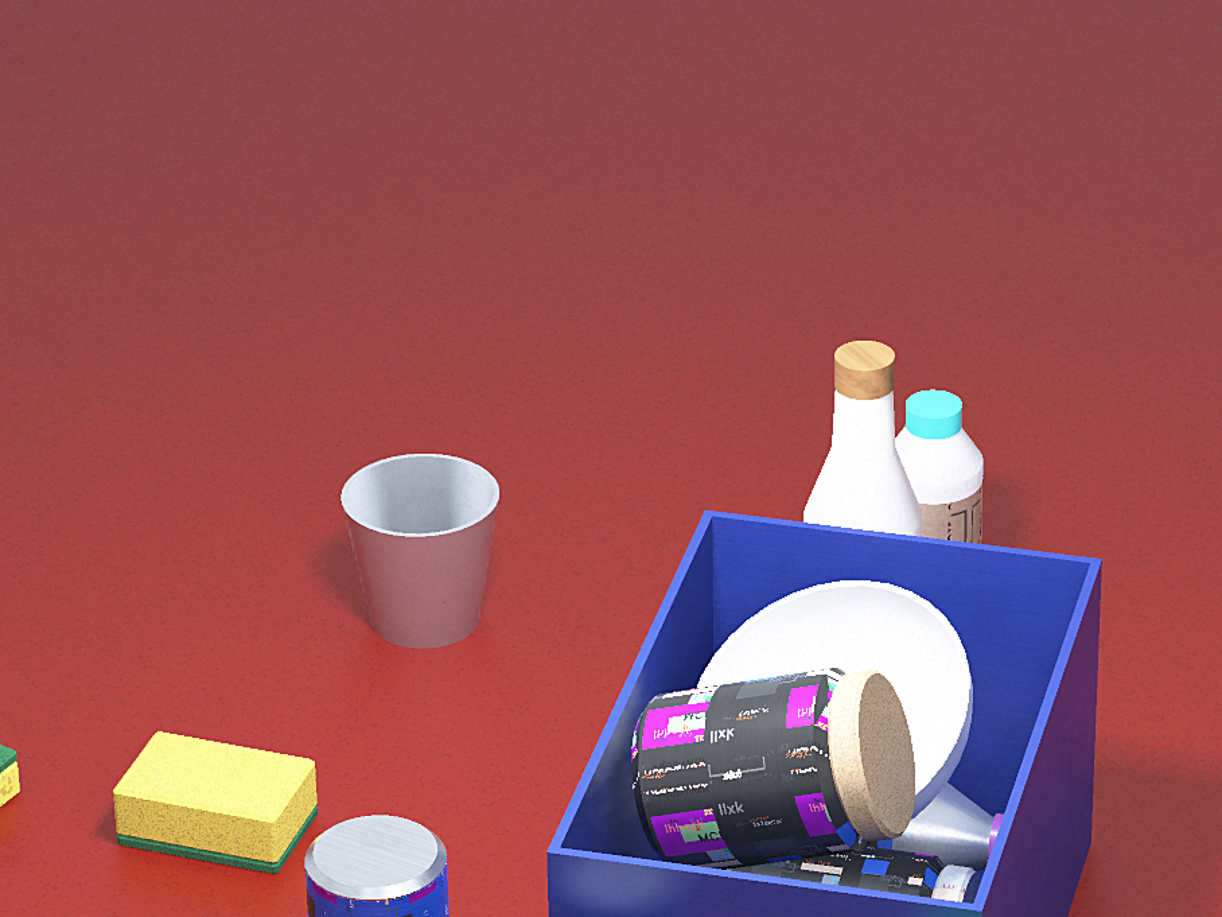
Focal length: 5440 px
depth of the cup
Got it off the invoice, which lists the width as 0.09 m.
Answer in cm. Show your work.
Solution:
Actual size ≈ 9.0 cm (as stated)
Edge pixels: (353, 550), (490, 550)
Size in the image = 490 - 353 = 137 px
Distance from the camera = focal length · actual size / size in the image = 5440 · 9.0 / 137 = 357.4 cm
